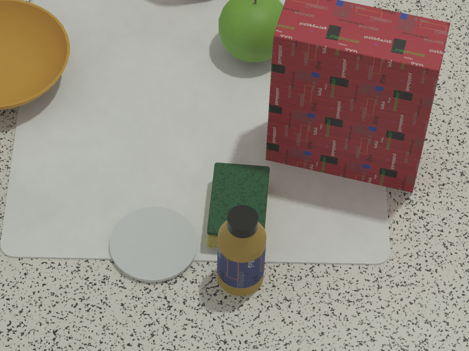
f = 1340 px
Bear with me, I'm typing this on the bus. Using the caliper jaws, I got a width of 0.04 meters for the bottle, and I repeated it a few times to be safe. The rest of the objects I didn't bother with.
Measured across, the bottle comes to 0.04 meters.
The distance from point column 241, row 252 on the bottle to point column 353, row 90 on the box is 0.17 meters.
